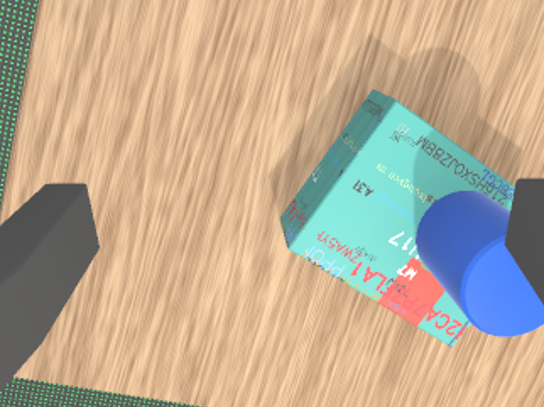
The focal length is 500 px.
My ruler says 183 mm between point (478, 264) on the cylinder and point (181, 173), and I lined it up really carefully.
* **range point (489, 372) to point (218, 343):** 209 mm
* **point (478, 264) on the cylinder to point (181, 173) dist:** 183 mm
